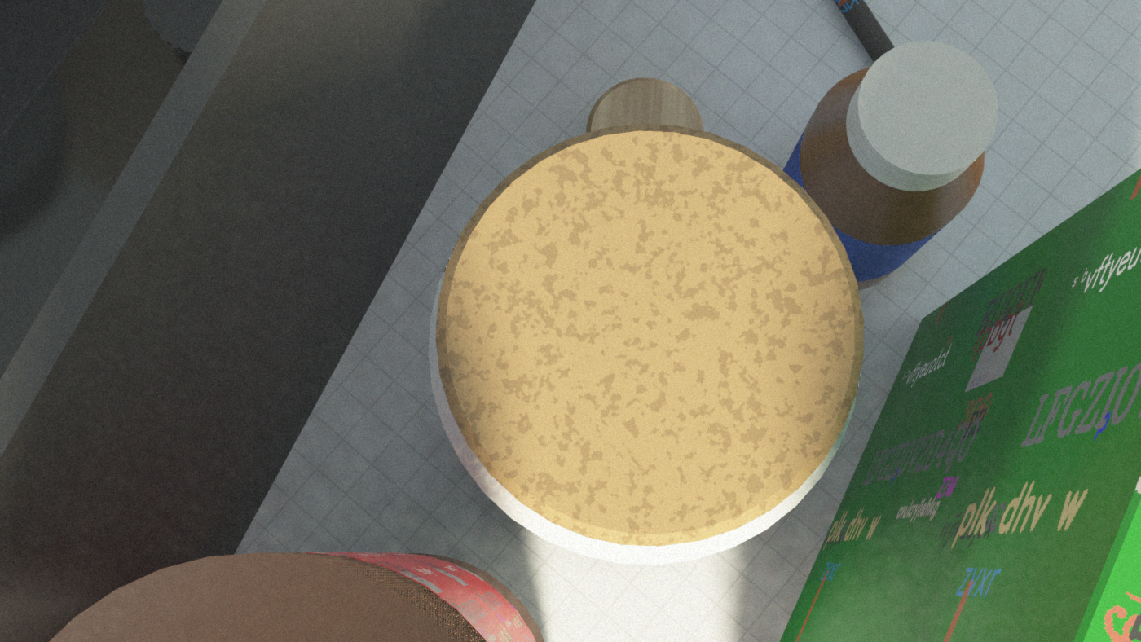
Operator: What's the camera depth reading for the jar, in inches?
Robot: 9.2
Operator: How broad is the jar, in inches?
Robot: 3
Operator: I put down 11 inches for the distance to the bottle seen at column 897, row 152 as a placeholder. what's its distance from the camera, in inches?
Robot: 11.2
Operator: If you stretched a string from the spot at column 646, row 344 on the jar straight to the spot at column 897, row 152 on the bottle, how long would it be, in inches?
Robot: 3.4
